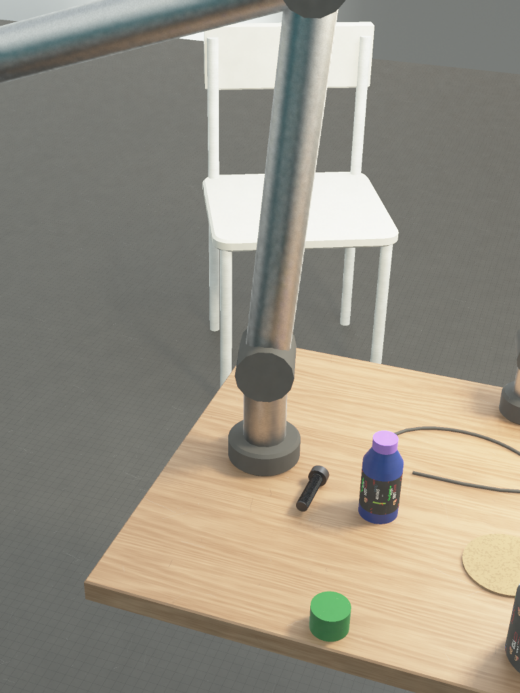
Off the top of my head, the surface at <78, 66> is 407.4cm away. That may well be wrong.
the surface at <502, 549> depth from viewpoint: 115cm
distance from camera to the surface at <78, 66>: 515cm
